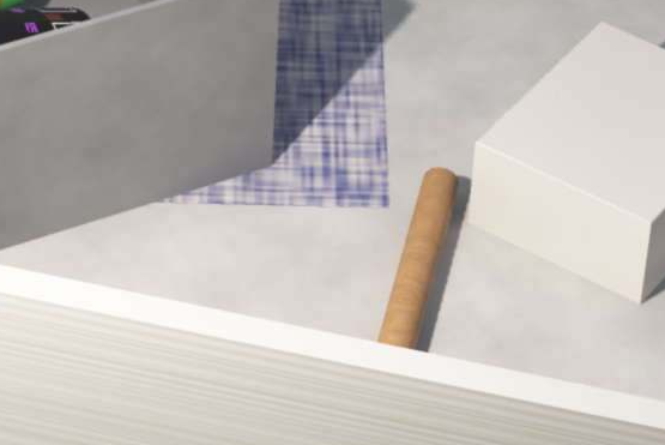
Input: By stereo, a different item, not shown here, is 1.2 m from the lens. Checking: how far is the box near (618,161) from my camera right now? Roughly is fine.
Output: 2.5 m
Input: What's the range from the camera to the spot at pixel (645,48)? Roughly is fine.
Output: 2.6 m
